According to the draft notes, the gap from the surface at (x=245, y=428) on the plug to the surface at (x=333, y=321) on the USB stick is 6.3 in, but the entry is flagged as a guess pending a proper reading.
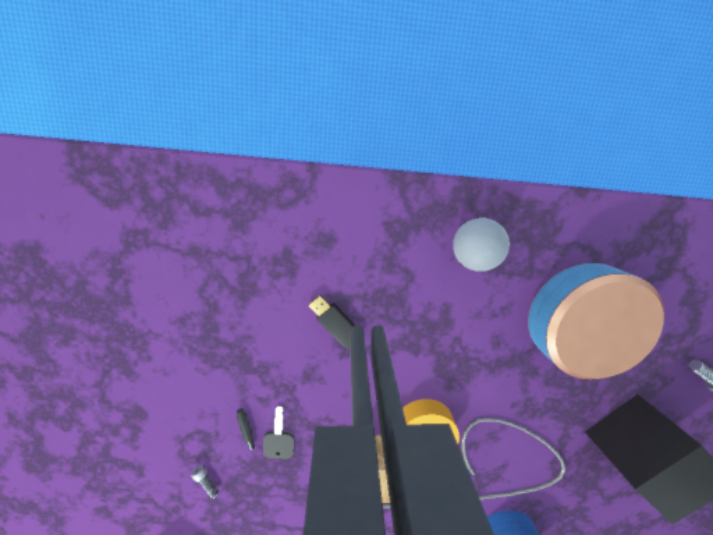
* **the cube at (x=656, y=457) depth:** 10.2 in
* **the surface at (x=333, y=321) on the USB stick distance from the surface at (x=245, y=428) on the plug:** 5 in
